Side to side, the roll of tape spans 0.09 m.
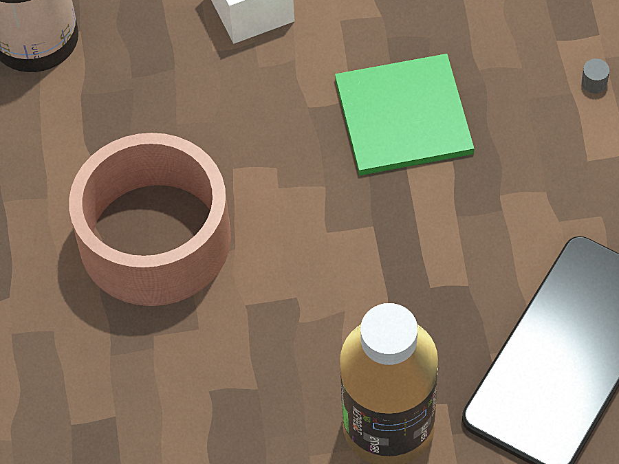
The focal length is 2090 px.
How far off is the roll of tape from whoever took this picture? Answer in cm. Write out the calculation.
Real size = 9.0 cm (your figure)
Edges: (76, 238), (226, 200)
Size in the image = sqrt((226 - 76)^2 + (238 - 200)^2) = 155 px
Depth = focal length * real size / size in the image = 2090 * 9.0 / 155 = 121.4 cm
